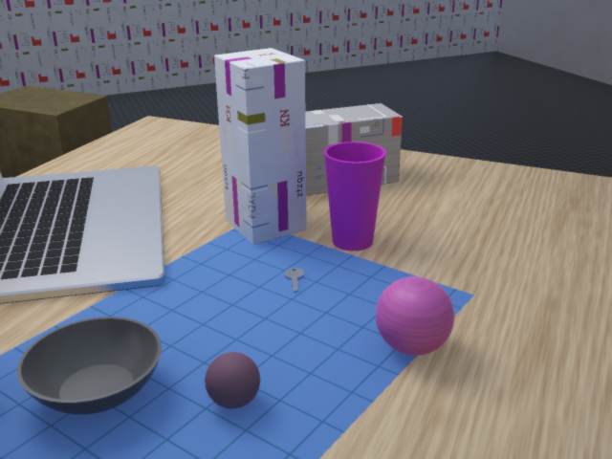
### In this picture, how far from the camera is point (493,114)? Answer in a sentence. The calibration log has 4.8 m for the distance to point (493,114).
Along the camera's viewing axis, point (493,114) is 4.8 m out.

